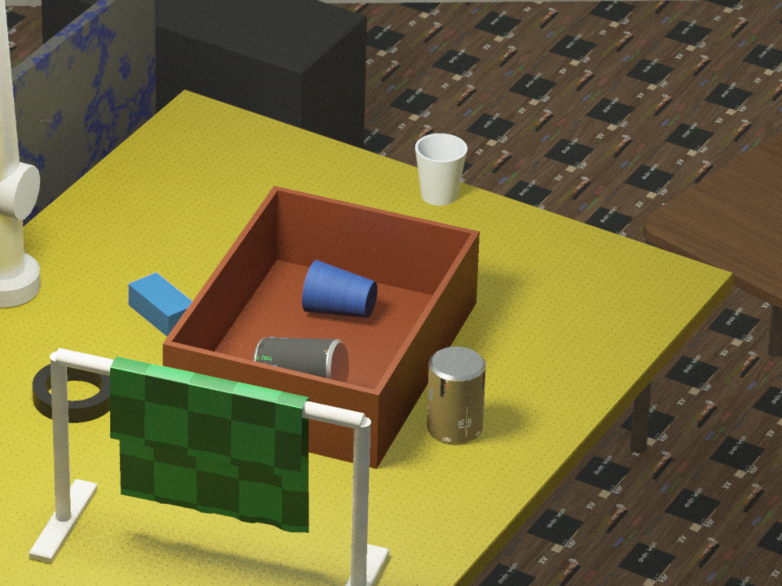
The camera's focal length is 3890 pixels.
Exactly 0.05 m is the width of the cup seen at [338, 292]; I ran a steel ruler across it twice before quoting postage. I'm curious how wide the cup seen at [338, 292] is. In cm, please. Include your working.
Real size ≈ 5.0 cm (from the question)
So the width is 5.0 cm.
